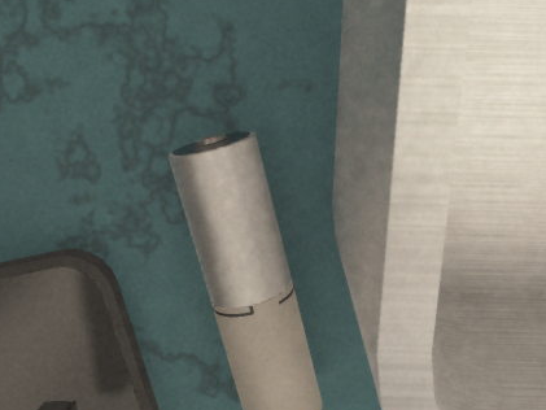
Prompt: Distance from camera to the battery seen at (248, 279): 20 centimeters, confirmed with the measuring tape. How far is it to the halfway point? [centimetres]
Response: 10 centimeters.

